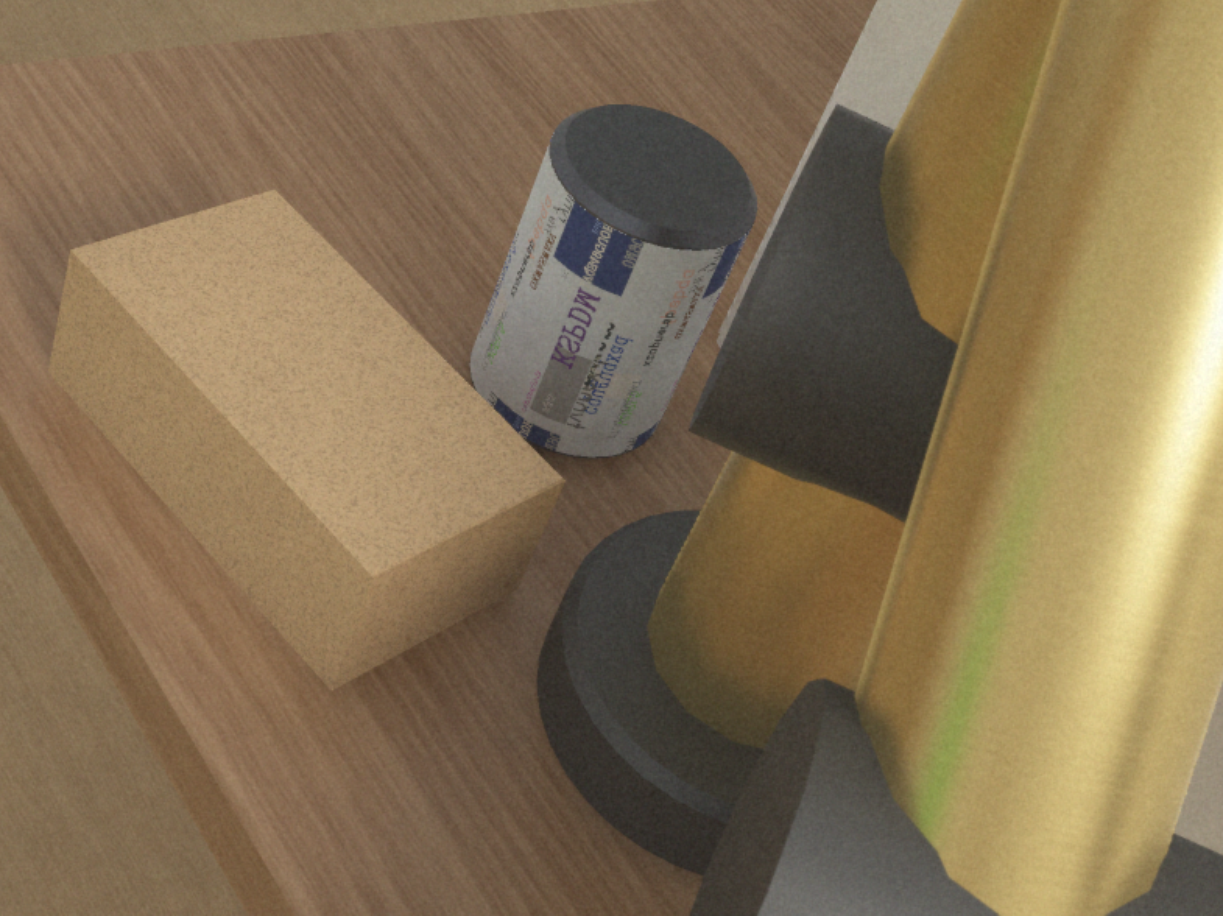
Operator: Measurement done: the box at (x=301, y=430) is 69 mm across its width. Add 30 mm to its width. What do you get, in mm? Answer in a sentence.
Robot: It works out to 99 mm.
